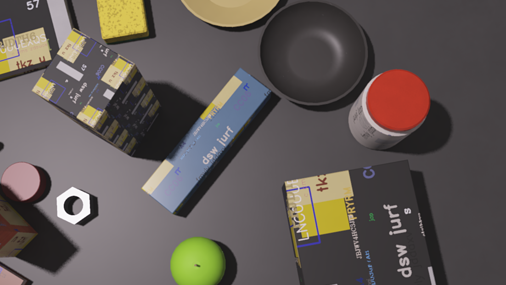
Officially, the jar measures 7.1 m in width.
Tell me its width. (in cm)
Roughly 7.1 cm. The 7.1 m figure must have the wrong number or unit.
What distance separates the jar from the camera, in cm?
69.5 cm
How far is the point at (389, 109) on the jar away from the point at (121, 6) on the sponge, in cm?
35.9 cm
